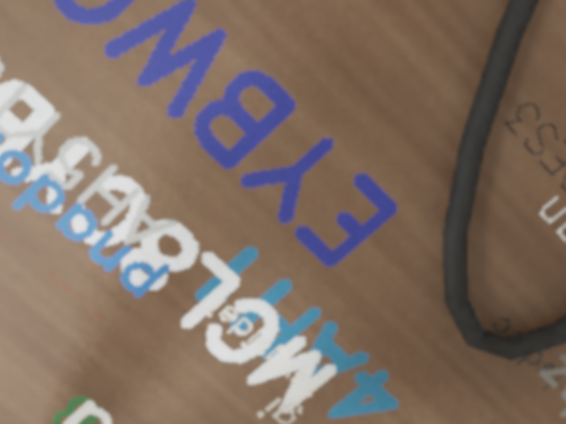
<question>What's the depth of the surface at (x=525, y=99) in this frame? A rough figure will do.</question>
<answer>approximately 0.14 m</answer>
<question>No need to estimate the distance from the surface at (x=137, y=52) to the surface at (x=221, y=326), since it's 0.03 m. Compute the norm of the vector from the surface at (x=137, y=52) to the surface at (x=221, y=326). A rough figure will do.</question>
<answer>0.03 m</answer>
